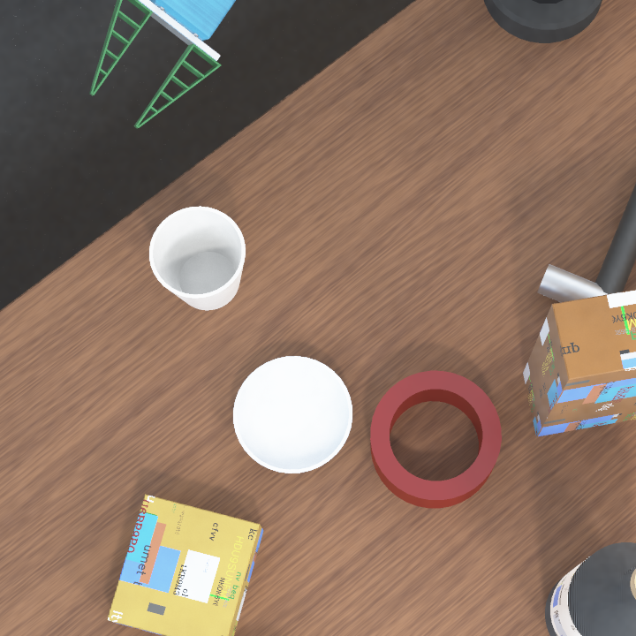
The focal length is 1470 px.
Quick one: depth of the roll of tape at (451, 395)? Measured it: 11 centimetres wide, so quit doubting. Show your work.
Actual span = 11.0 cm (your figure)
Endpoints: (370, 439), (501, 439)
Apparent span = 501 - 370 = 131 px
Depth = focal length × actual span / apparent span = 1470 × 11.0 / 131 = 123.4 cm
